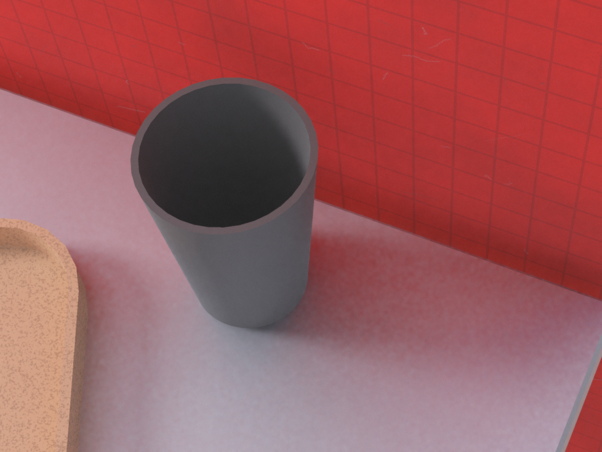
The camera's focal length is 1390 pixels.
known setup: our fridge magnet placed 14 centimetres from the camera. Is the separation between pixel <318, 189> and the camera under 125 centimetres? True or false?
True
